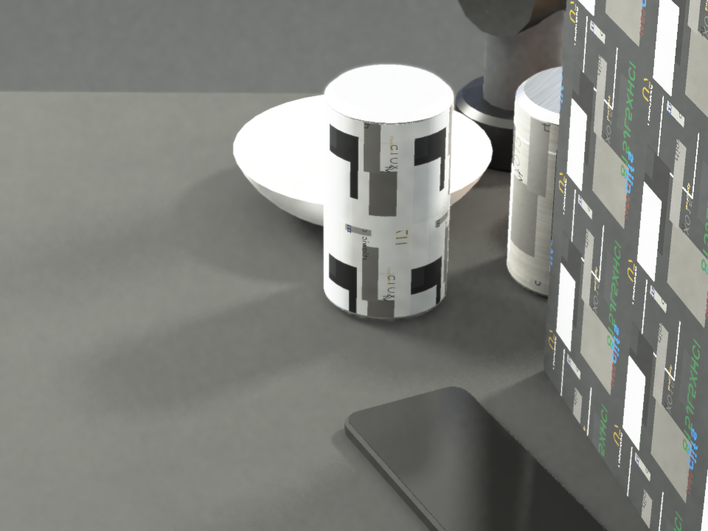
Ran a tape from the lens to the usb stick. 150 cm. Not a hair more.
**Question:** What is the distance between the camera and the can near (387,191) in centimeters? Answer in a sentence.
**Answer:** Its depth is about 106.7 cm.

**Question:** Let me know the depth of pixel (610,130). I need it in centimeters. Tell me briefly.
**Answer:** 93.7 cm or so.

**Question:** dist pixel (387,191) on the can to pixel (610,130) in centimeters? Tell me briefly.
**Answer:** Around 16.4 cm.

